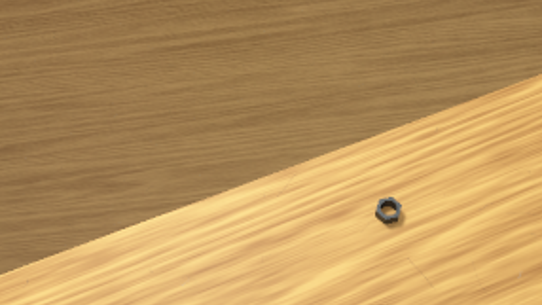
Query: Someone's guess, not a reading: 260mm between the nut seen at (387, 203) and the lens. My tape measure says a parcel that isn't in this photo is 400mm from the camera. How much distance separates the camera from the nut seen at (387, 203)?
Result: 270mm
